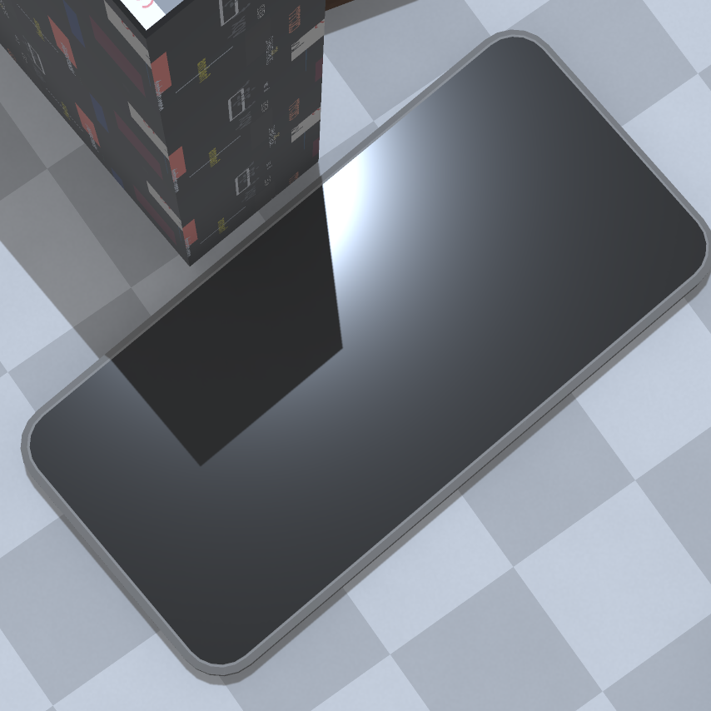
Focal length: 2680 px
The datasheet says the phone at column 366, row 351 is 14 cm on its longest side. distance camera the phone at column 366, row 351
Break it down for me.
Physical span ≈ 14.0 cm, as given
Edge pixels: (109, 567), (624, 131)
Span in the image = √((624 - 109)² + (567 - 131)²) = 675 px
Depth = focal length × physical span / span in the image = 2680 × 14.0 / 675 = 55.6 cm
